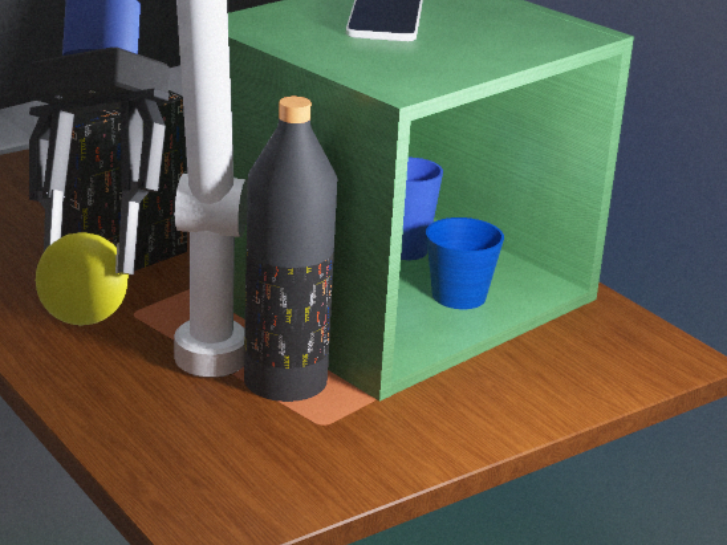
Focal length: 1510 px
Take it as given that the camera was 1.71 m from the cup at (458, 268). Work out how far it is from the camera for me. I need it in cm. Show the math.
Depth ≈ 171.0 cm (from the question)
Answer: 171.0 cm
